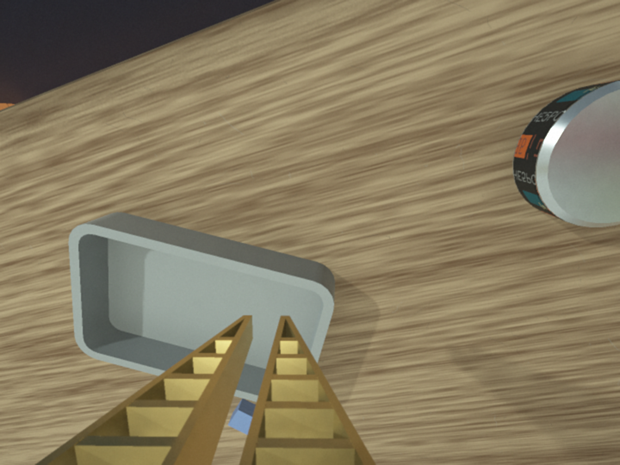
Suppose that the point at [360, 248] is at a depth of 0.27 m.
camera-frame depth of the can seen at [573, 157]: 0.19 m
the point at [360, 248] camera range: 0.27 m
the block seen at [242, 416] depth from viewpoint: 0.33 m
